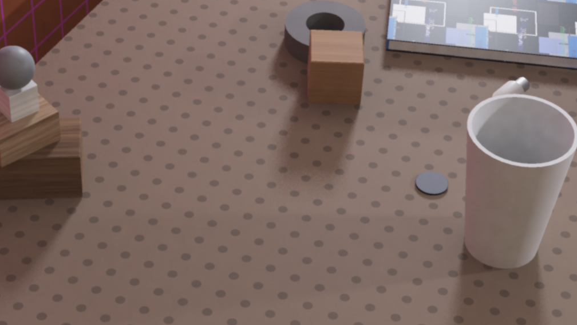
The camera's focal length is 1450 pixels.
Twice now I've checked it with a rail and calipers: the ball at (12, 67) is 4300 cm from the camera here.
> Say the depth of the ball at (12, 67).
I think there's been a mix-up: it looks like 97.8 cm, not 4300 cm.
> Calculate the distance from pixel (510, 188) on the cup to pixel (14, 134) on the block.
34.2 cm
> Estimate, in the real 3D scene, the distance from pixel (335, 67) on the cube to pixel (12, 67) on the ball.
26.3 cm
